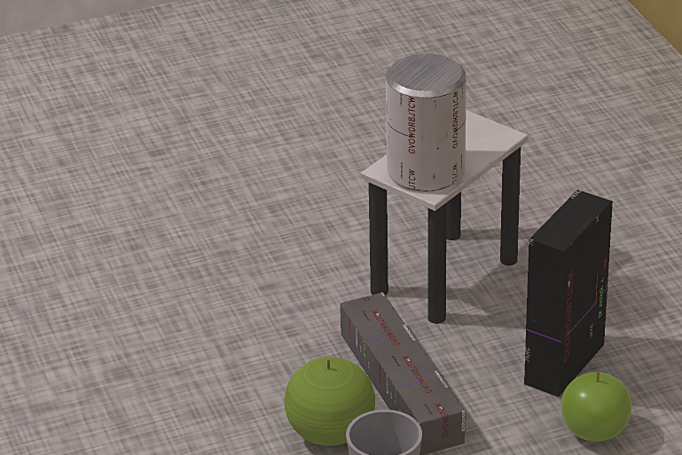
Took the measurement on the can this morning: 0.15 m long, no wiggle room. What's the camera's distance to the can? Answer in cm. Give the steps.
Physical span = 15.0 cm (as stated)
Edges: (426, 53), (426, 191)
Apparent span = 191 − 53 = 138 px
Focal length ≈ 2300 px
Distance from the camera = focal length × physical span / apparent span = 2300 × 15.0 / 138 = 250.0 cm
